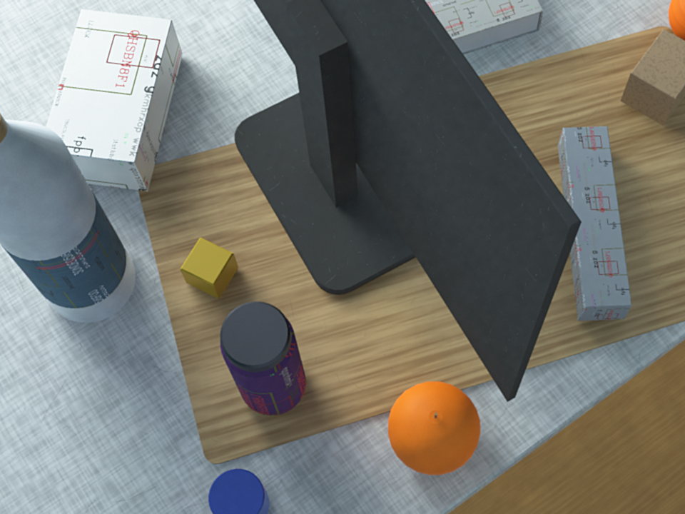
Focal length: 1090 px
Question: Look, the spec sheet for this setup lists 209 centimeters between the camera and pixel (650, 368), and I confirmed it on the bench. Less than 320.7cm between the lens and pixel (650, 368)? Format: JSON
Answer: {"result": true}

